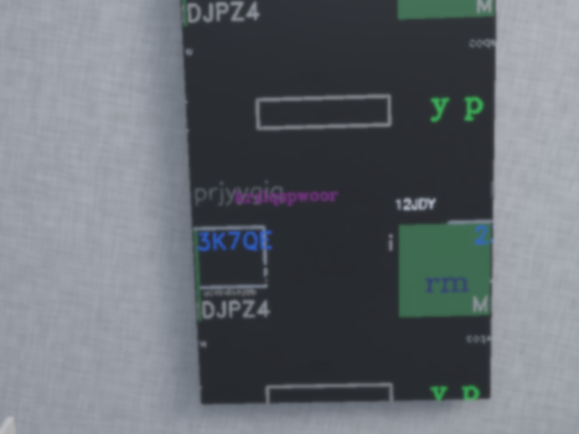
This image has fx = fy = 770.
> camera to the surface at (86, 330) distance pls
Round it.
41 cm
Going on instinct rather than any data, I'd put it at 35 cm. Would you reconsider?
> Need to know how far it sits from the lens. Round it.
41 cm
